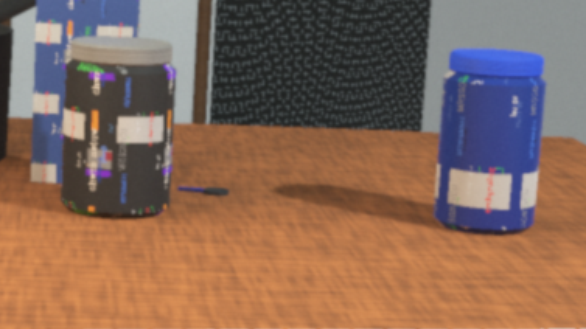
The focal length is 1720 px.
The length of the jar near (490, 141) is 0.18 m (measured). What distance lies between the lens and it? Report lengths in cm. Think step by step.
Physical size ~ 18.0 cm (given)
Edges: (482, 233), (497, 50)
Apparent size = sqrt((497 - 482)**2 + (233 - 50)**2) = 184 px
Depth = focal length * physical size / apparent size = 1720 * 18.0 / 184 = 168.3 cm
